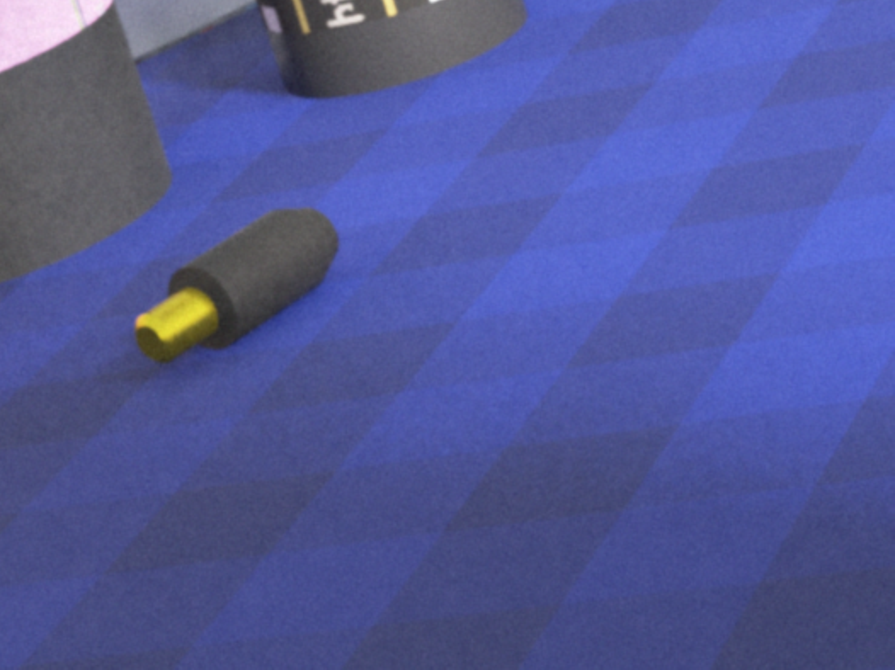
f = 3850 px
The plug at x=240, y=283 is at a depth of 67 cm.
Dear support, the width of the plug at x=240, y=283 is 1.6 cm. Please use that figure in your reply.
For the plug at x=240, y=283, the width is 1.6 cm.
